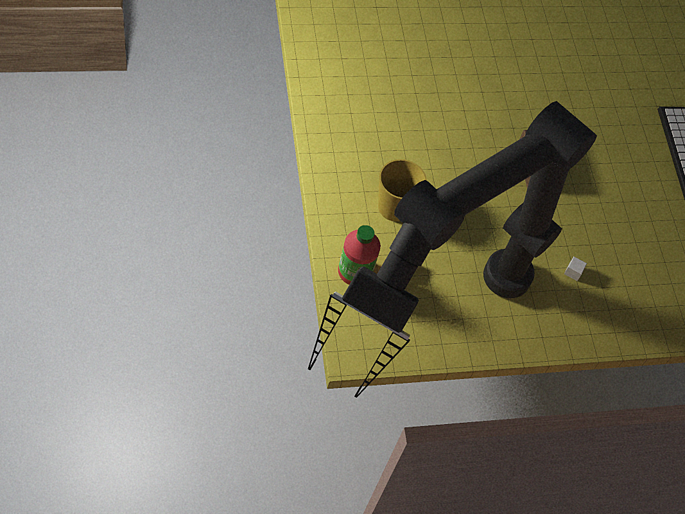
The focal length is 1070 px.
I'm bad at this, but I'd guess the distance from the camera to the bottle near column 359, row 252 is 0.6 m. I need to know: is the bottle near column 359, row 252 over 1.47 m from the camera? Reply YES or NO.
YES
